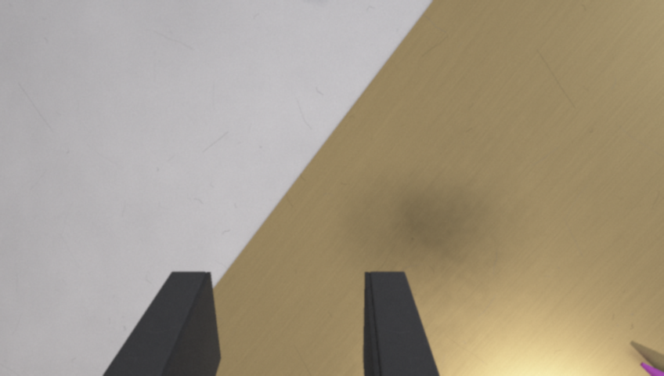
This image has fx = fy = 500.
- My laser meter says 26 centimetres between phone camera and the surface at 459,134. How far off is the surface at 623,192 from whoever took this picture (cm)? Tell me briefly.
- The range from the camera to the surface at 623,192 is 24 centimetres.
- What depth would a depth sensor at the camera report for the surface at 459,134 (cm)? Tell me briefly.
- Relative to the camera, the surface at 459,134 sits at a depth of 26 centimetres.
